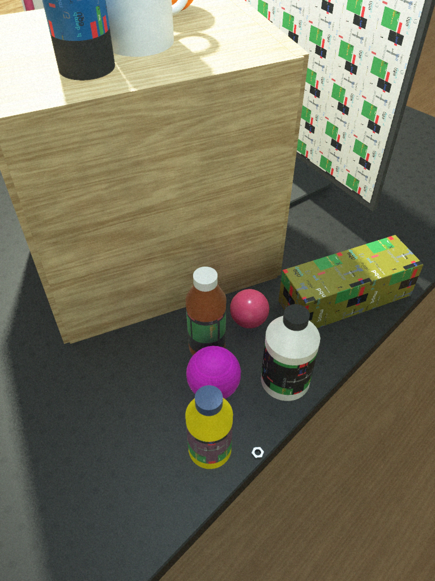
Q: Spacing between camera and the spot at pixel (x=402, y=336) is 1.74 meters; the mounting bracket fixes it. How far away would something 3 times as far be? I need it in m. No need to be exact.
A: 5.22 meters
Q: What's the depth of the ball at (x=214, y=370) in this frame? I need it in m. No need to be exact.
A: 0.65 meters
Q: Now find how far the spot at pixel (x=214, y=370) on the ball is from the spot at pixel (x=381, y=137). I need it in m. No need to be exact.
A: 0.41 meters
